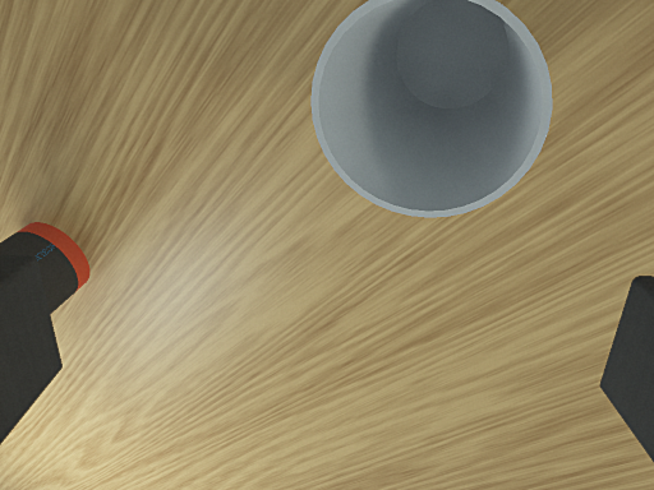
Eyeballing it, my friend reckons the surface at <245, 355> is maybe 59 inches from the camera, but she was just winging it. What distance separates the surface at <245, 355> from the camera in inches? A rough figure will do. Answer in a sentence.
The z-distance from the camera to the surface at <245, 355> is 17 inches.
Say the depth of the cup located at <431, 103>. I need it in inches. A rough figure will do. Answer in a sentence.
The distance between the lens and the cup located at <431, 103> is 10 inches.
